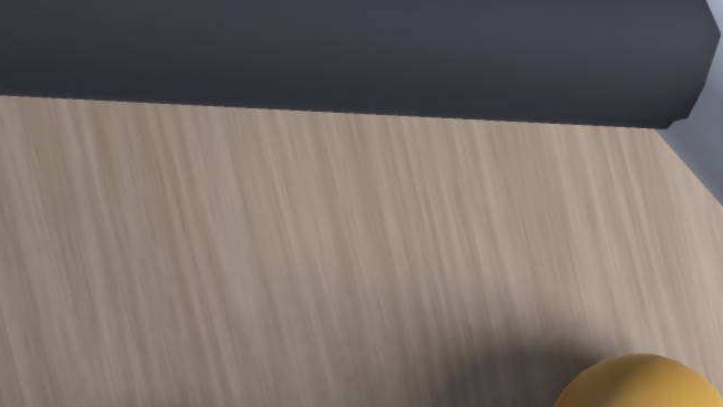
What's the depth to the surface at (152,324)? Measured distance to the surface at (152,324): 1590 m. That 1590 m doesn't fit this picture. I'd estimate 1590 mm.
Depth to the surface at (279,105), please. About 1215 mm.
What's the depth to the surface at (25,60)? About 1171 mm.
